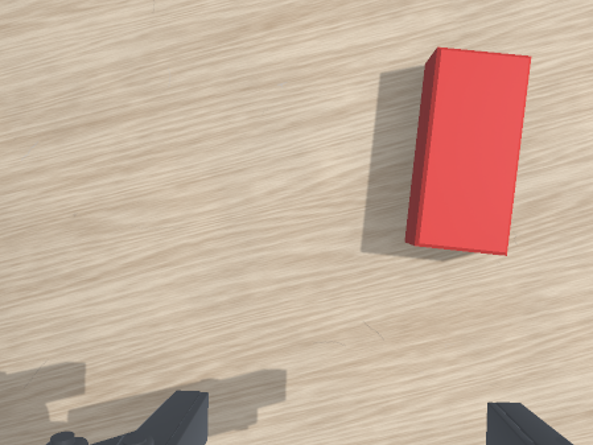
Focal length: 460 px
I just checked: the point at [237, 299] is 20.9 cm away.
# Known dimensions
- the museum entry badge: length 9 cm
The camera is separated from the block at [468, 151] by 17.9 cm.
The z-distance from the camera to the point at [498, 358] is 20.4 cm.
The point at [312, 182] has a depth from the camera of 20.6 cm.
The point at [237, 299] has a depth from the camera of 20.9 cm.
